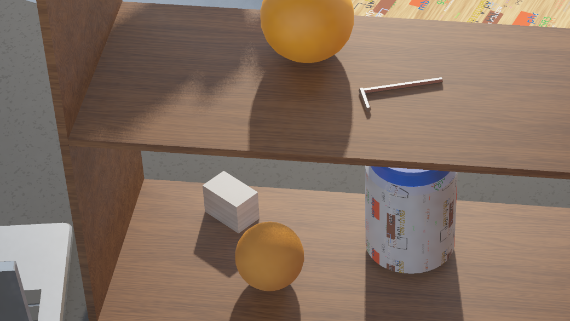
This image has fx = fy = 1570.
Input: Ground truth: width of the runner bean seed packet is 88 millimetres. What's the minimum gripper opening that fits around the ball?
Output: 55 millimetres
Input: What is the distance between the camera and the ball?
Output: 1261 millimetres
